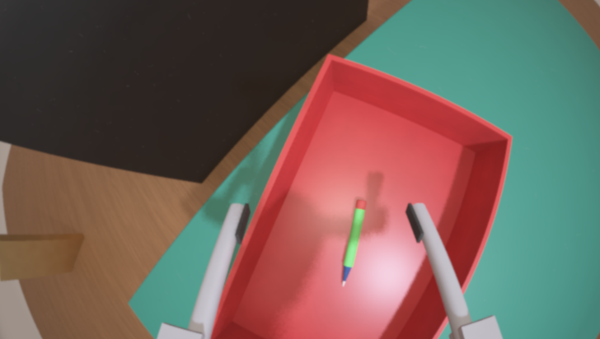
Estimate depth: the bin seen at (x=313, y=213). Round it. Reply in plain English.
The depth is 9 inches.
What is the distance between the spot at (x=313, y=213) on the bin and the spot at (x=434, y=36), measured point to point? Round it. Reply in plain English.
The distance is about 11 inches.
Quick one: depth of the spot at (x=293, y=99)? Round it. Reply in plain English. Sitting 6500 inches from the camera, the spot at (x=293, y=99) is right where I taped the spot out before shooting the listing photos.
Roughly 37 inches. The 6500 inches figure must have the wrong number or unit.
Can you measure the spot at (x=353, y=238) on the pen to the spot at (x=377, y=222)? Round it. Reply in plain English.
Straight line: 1 inch.
